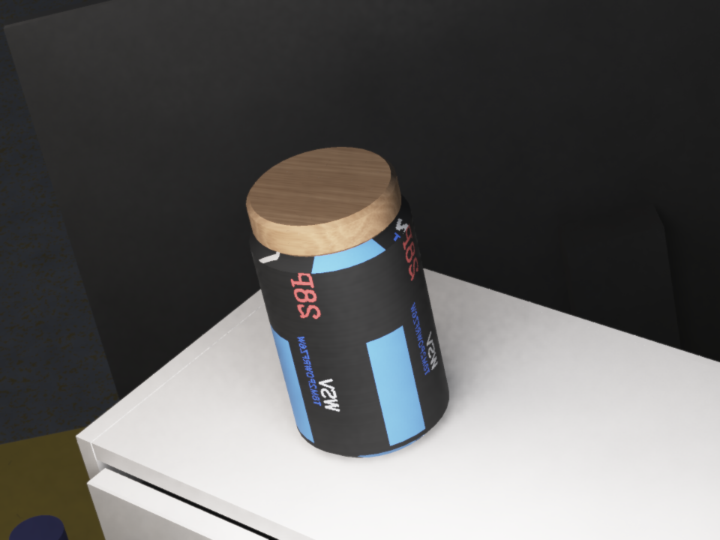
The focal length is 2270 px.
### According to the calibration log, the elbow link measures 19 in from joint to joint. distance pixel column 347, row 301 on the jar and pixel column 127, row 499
6.1 in

